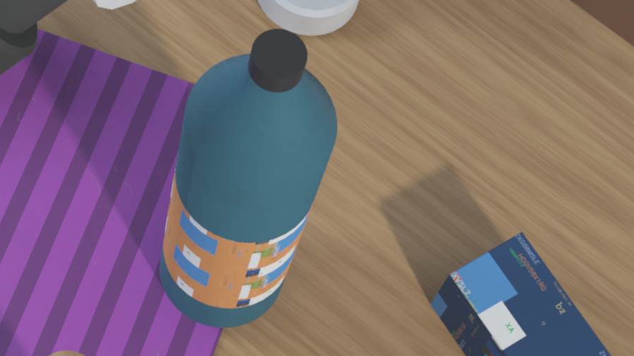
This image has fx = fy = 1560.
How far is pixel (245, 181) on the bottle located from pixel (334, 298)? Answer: about 10.1 inches
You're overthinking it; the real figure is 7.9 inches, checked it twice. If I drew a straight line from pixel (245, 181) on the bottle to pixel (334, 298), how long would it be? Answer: 7.9 inches
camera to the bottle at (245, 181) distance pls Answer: about 27 inches
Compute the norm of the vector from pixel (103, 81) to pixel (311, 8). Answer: about 5 inches
